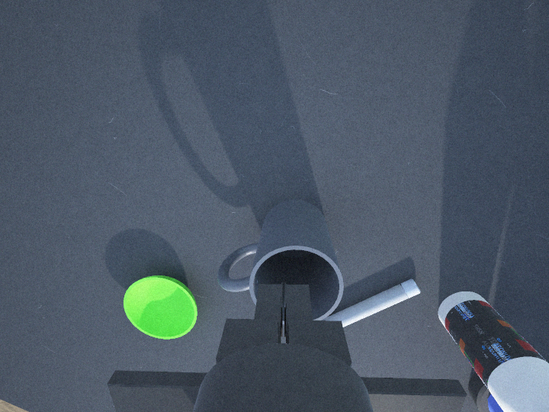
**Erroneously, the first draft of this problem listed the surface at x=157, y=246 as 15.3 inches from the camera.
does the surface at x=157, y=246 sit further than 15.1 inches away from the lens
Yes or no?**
No.

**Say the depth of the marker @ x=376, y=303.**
12 inches.

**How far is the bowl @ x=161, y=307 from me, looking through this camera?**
13.2 inches.

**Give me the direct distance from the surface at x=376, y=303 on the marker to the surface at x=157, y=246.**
9.7 inches.

